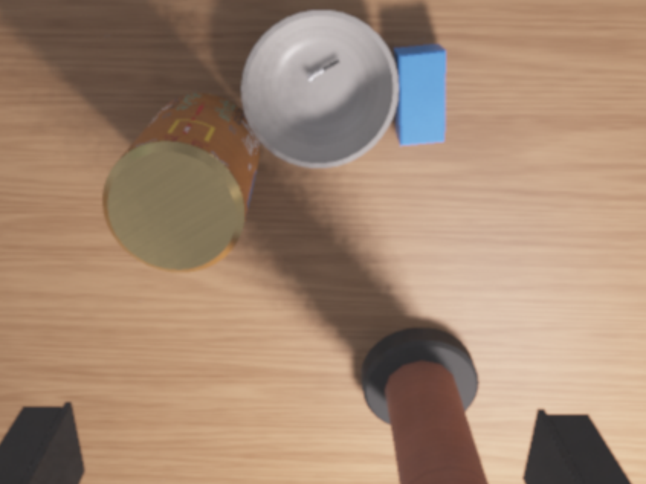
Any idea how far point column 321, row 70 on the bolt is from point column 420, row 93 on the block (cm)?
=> The distance is about 6.2 centimetres.
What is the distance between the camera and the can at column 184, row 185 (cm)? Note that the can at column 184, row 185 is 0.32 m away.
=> That's given as 32 centimetres.
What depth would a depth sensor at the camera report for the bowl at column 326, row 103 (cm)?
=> It's 41.6 centimetres away.
